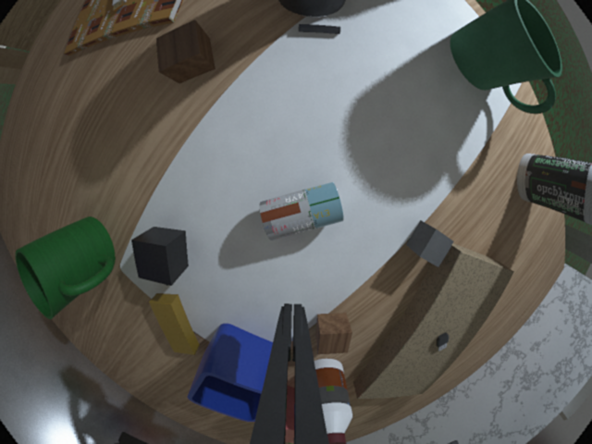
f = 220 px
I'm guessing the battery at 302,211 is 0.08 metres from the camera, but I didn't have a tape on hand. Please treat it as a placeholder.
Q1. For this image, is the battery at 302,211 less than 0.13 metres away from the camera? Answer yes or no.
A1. no

